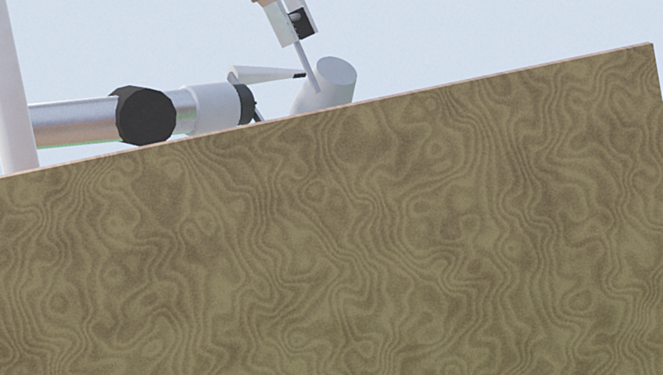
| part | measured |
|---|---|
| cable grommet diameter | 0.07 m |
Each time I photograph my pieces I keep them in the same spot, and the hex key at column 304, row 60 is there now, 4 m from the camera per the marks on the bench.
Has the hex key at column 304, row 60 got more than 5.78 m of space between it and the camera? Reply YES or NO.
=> NO
